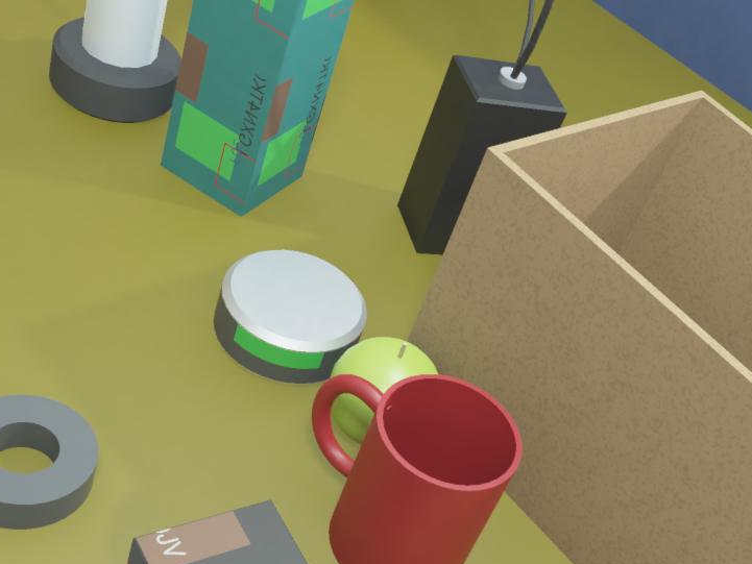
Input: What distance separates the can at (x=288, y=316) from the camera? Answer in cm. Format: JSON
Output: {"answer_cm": 65.9}
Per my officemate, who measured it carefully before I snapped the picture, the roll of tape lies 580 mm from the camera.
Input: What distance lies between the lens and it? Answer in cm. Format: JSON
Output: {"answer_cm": 58}
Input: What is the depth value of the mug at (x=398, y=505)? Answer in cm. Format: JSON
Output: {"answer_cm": 58.2}
